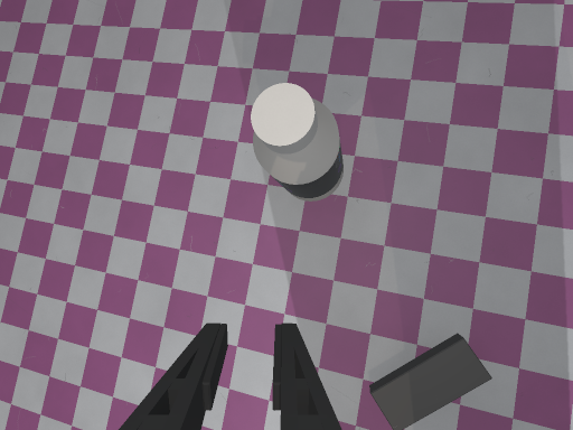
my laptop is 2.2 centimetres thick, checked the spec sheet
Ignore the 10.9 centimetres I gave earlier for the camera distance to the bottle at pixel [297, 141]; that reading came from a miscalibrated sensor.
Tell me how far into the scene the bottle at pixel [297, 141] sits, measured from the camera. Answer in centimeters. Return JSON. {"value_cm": 15.2}
